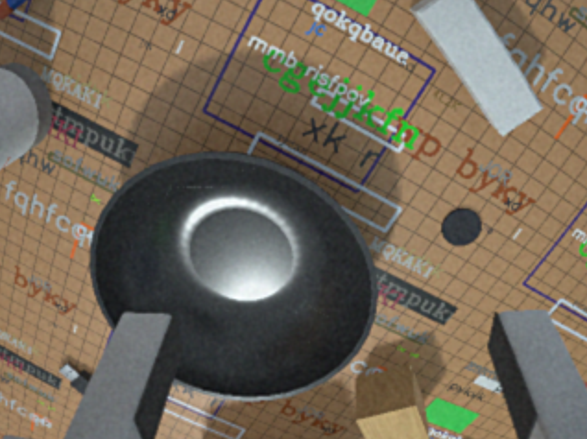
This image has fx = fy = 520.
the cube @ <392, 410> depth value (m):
0.277
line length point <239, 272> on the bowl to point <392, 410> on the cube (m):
0.116
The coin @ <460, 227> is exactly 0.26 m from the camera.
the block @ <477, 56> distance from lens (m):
0.198
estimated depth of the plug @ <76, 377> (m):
0.332
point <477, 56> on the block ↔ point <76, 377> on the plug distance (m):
0.318
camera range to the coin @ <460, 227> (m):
0.26
